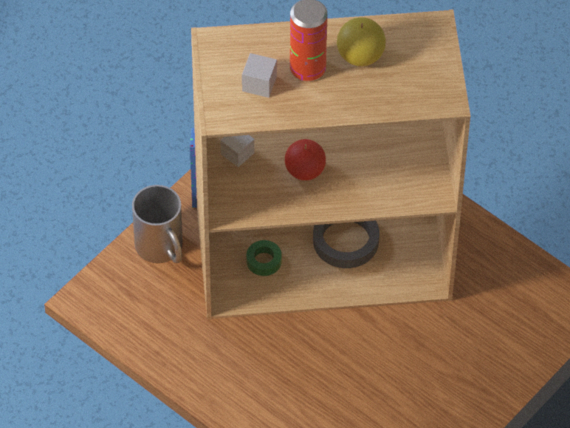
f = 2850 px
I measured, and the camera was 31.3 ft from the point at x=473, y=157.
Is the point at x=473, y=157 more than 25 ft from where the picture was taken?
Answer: yes
